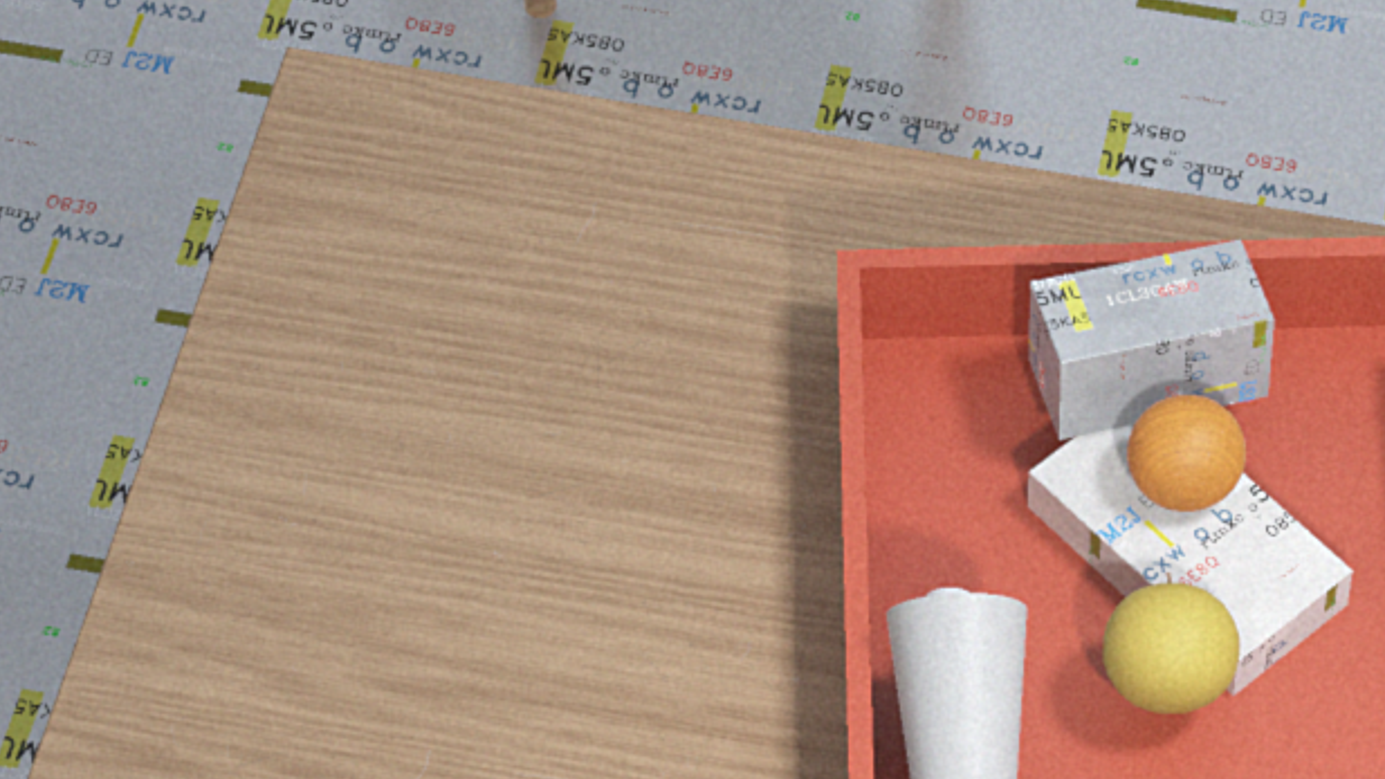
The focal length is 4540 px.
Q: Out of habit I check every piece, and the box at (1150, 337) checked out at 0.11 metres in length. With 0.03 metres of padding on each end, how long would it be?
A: 0.17 metres
